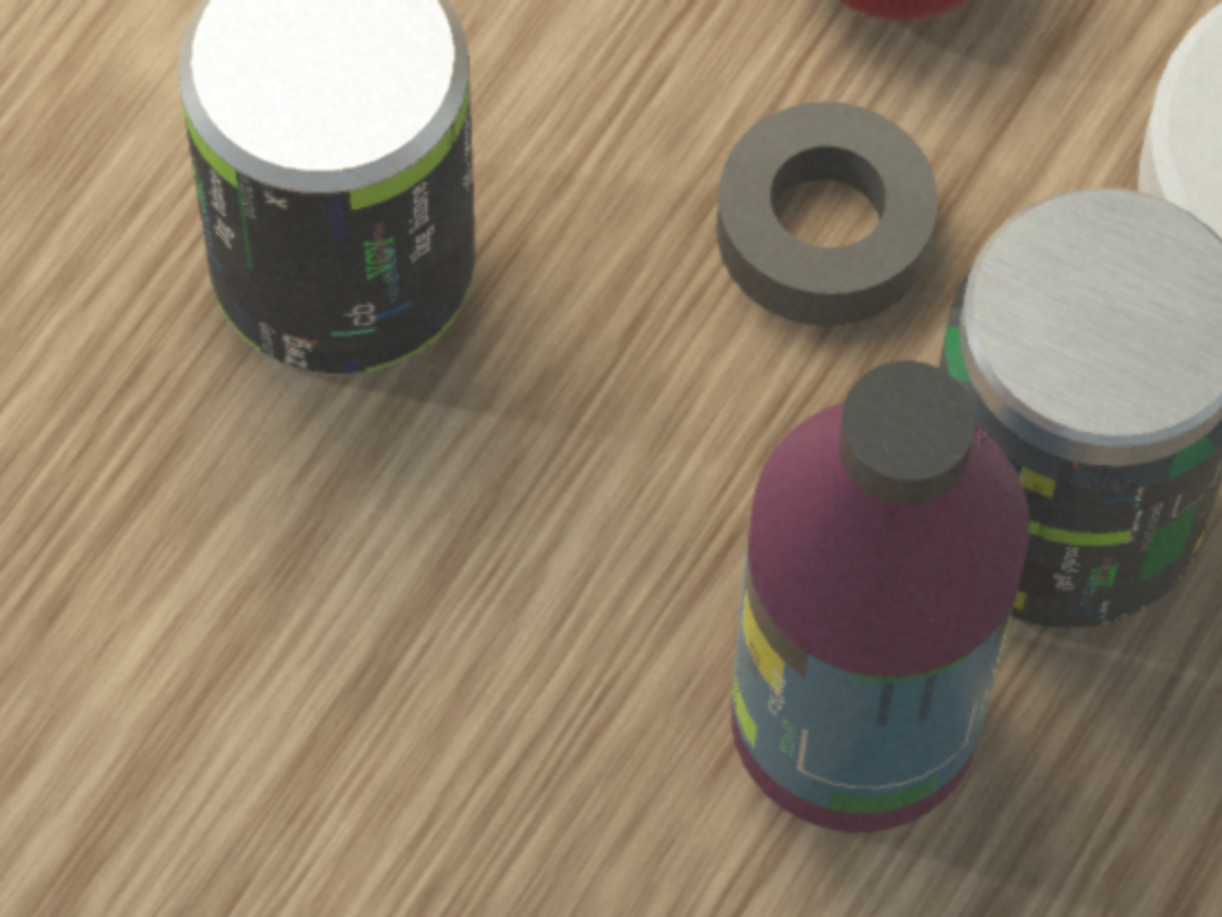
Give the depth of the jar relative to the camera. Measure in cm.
99 centimetres
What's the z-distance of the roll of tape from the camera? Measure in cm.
114 centimetres
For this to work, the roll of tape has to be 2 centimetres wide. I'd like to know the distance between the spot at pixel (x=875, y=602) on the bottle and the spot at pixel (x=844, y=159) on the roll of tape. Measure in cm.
22 centimetres
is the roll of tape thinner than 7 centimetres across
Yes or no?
yes
